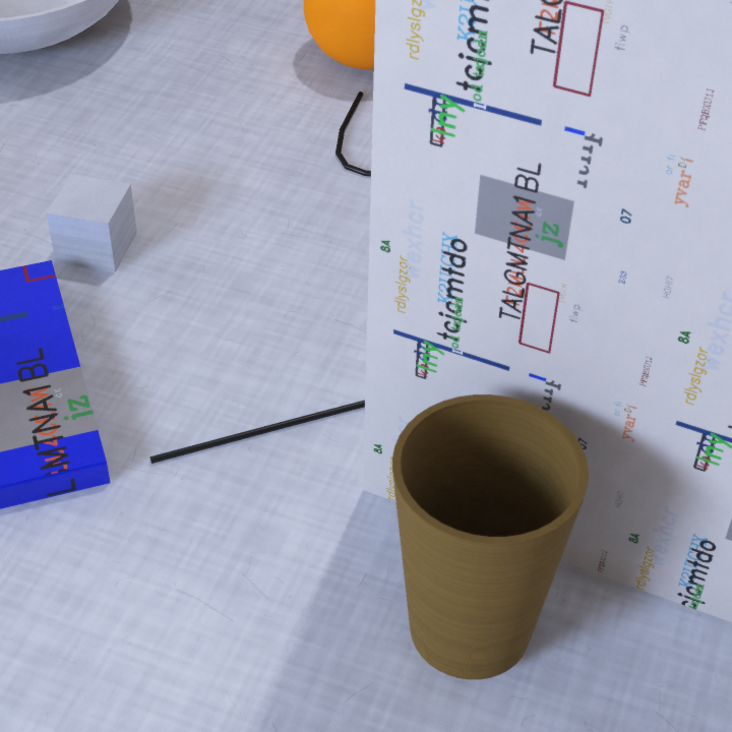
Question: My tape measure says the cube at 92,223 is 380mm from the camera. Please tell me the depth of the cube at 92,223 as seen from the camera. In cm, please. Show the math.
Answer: Distance = 38.0 cm, as given
So the depth is 38.0 cm.
